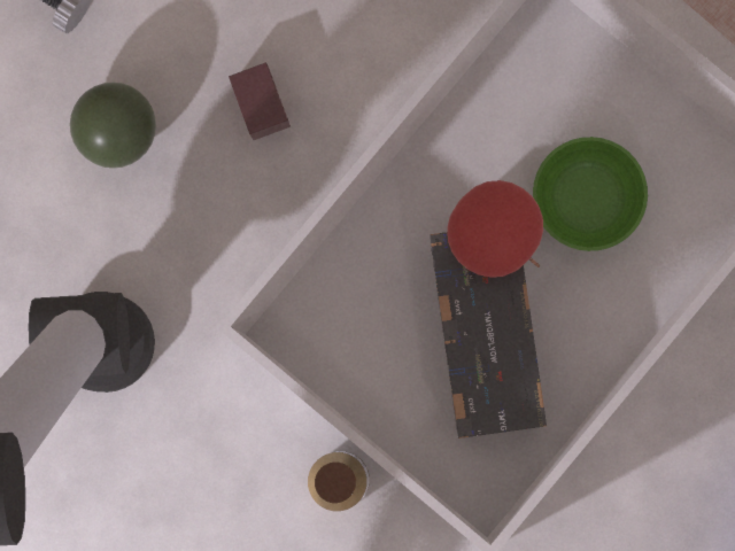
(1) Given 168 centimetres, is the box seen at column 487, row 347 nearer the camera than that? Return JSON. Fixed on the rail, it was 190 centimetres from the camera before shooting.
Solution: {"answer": false}
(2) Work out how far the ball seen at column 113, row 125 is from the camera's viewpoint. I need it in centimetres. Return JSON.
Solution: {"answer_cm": 192}
